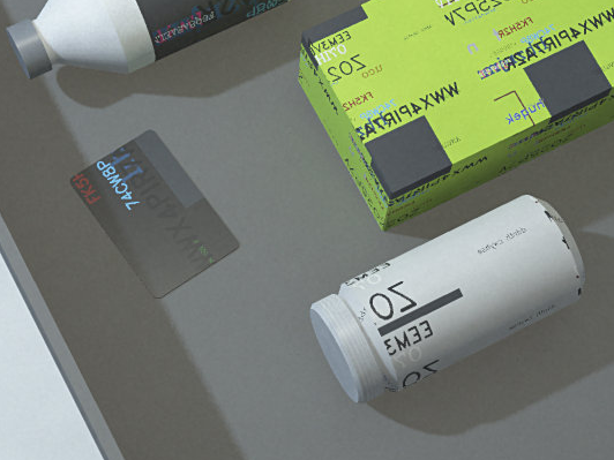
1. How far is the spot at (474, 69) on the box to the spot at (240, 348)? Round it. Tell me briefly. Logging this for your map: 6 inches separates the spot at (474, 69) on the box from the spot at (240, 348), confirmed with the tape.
Using the given value, 6 inches.
